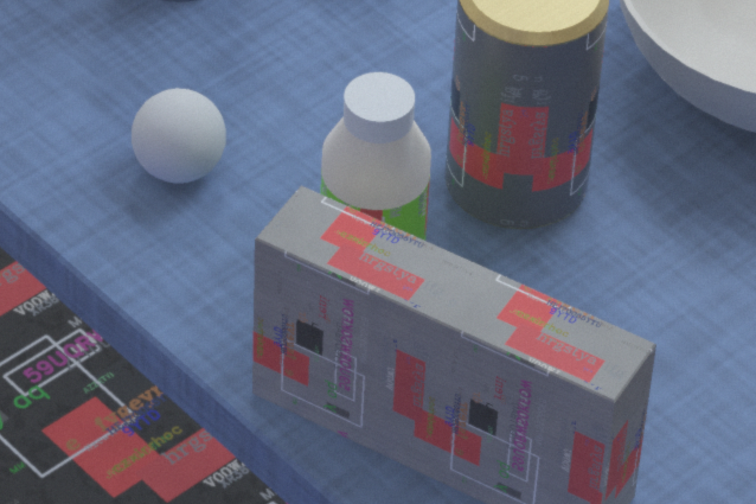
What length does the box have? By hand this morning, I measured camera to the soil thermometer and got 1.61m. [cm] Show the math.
Depth ≈ 138.2 cm
Edge pixels: (254, 274), (640, 456)
Span in the image = √((640 − 254)² + (456 − 274)²) = 427 px
Focal length ≈ 3340 px
True span = depth × span in the image ÷ focal length = 138.2 × 427 ÷ 3340 = 17.7 cm
